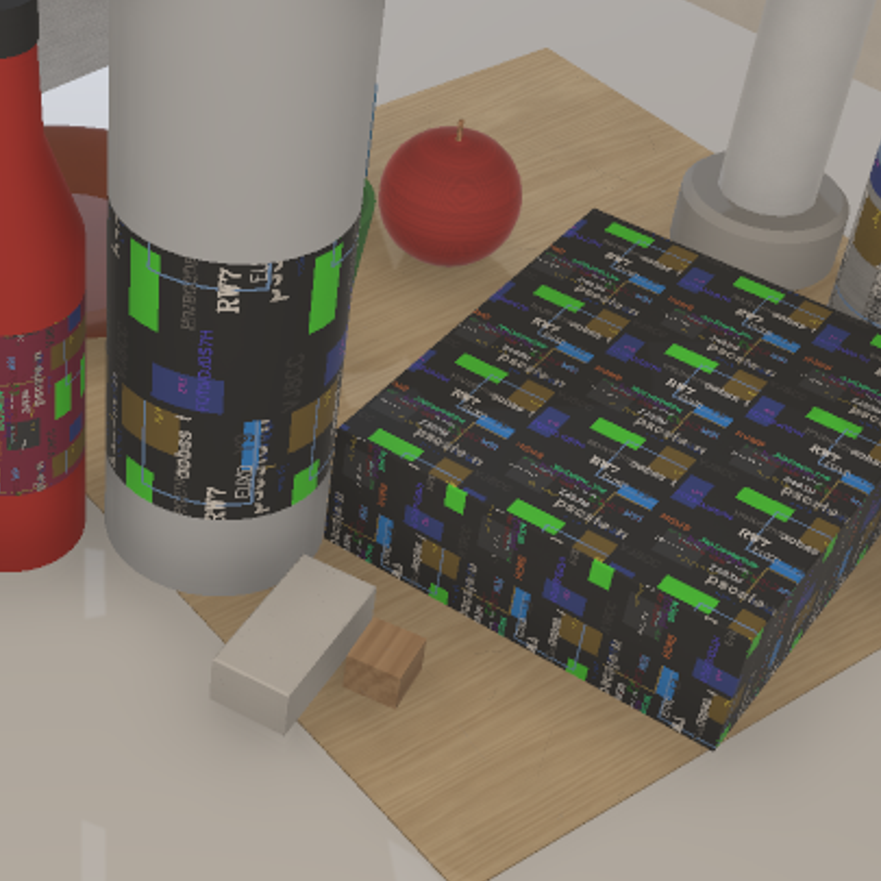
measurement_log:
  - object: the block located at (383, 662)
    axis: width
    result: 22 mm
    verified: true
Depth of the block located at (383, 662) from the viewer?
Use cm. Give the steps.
Actual size = 2.2 cm (given)
Edges: (352, 648), (416, 676)
Size in the image = √((416 - 352)² + (676 - 648)²) = 70 px
Focal length ≈ 1900 px
Depth = focal length × actual size / size in the image = 1900 × 2.2 / 70 = 59.7 cm
